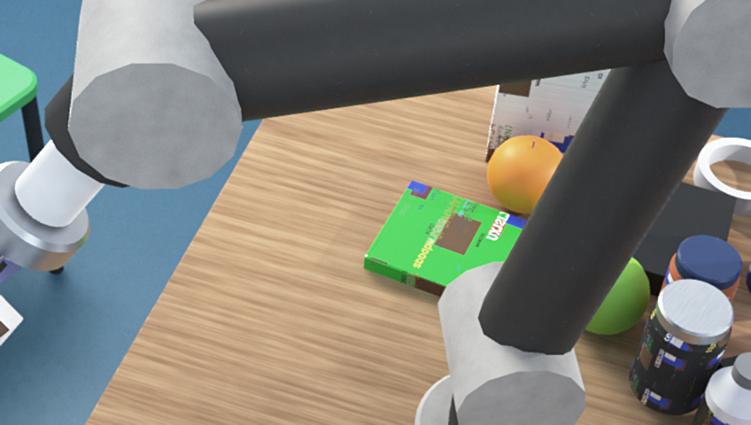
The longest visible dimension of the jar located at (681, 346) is 0.128 metres.
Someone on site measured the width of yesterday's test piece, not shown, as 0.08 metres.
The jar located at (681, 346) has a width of 0.068 metres.
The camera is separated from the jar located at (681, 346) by 1.091 metres.
